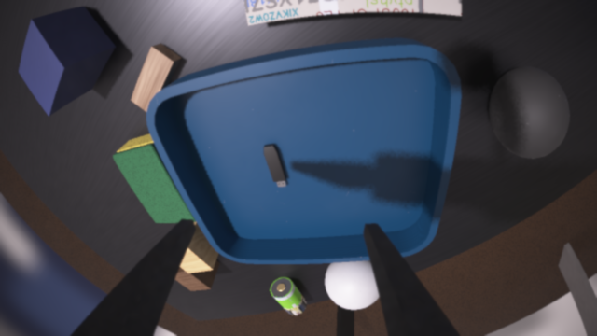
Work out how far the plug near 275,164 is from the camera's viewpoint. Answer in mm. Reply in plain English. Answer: The scene depth at the plug near 275,164 is 211 mm.
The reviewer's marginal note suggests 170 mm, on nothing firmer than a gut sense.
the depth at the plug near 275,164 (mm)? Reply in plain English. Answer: In camera coordinates, the plug near 275,164 has a depth of 211 mm.
